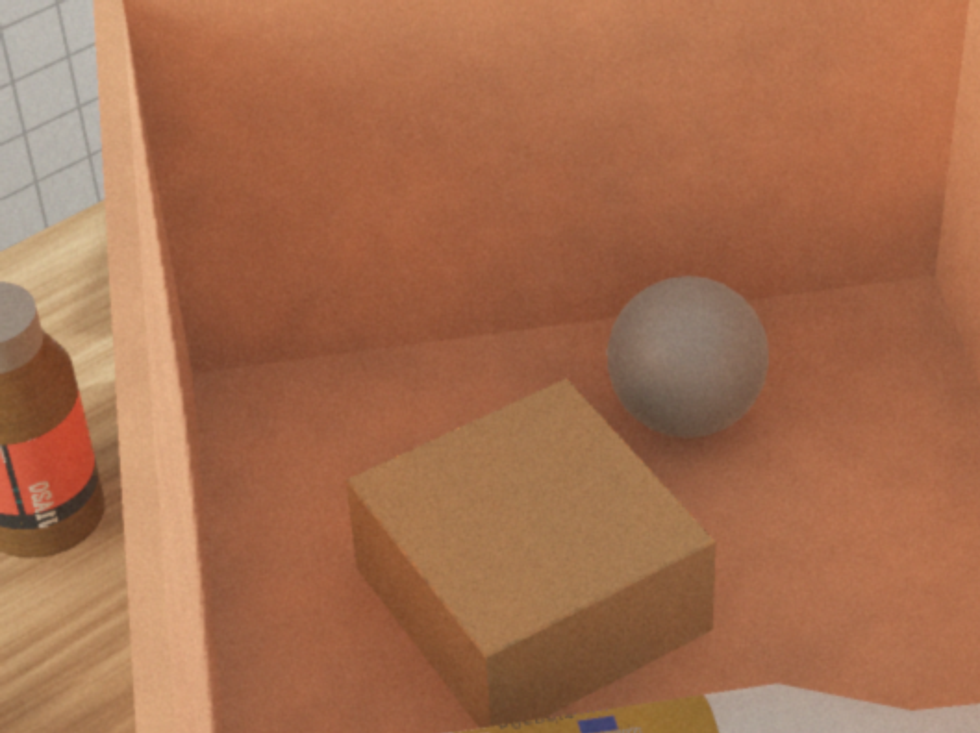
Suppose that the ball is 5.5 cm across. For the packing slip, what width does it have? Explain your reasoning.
Real span = 5.5 cm (your figure)
There's nothing to calculate: the width is 5.5 cm.
